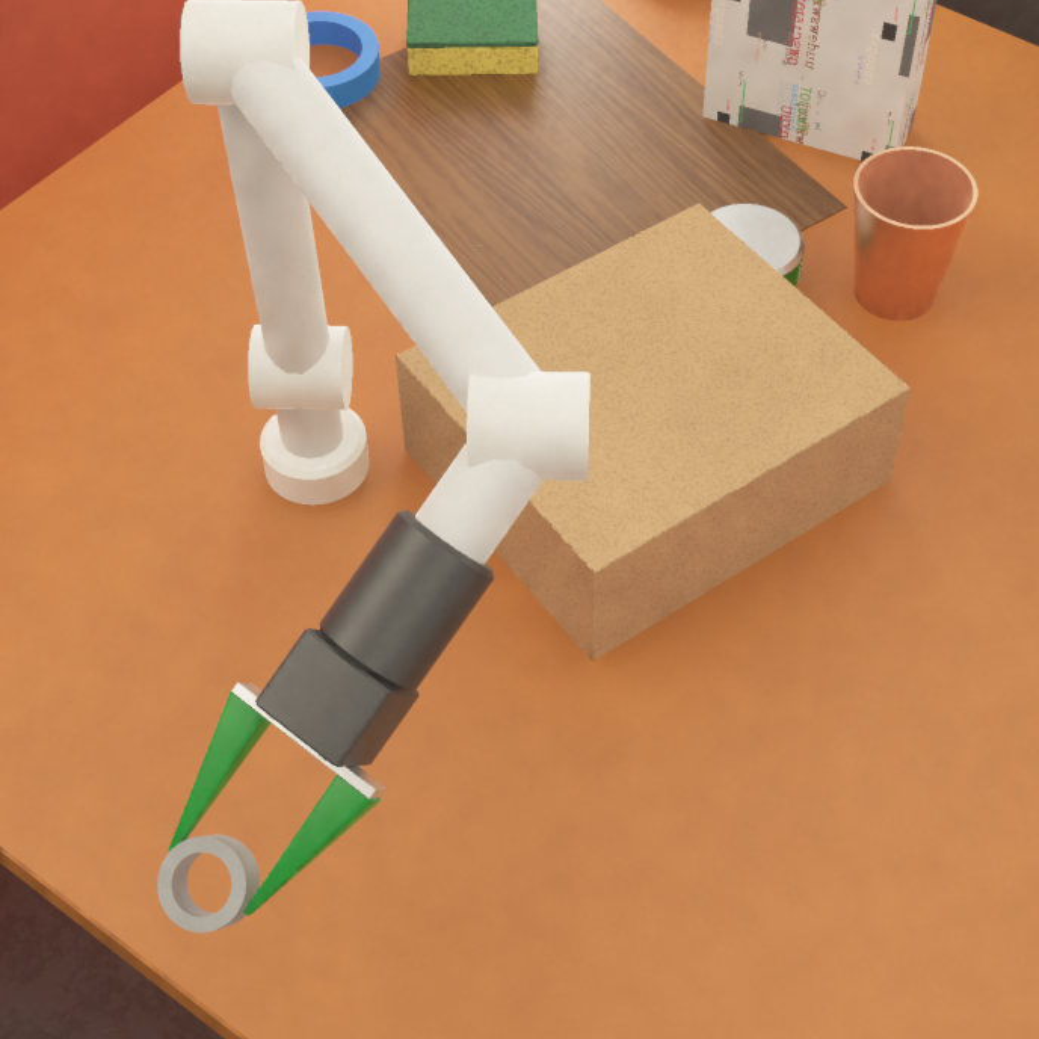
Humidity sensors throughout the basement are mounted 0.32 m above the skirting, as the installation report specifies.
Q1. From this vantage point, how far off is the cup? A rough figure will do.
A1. 1.3 m

